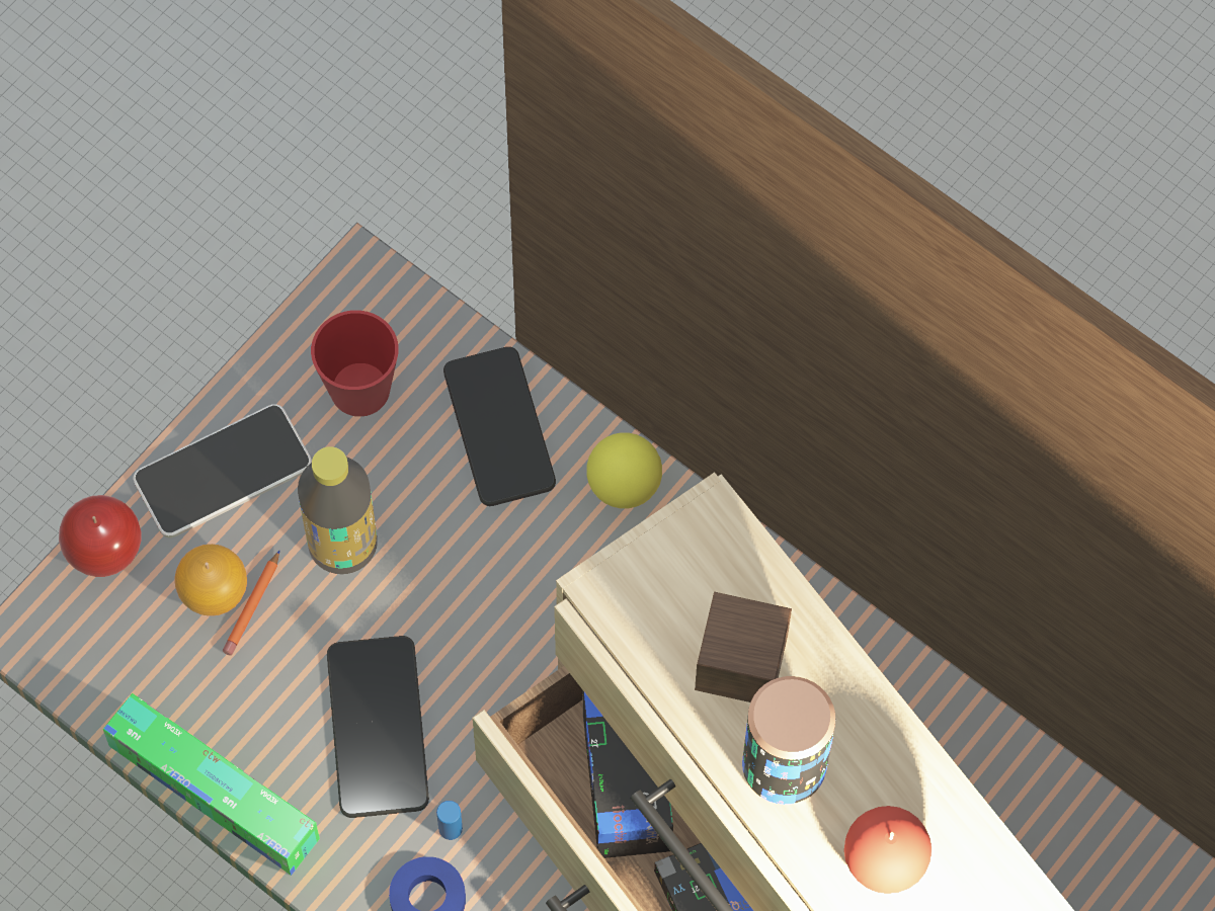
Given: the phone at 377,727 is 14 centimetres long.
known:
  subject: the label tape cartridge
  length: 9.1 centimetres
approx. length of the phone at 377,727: 14 centimetres.
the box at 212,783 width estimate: 4 centimetres.
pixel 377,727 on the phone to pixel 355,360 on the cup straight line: 31 centimetres.
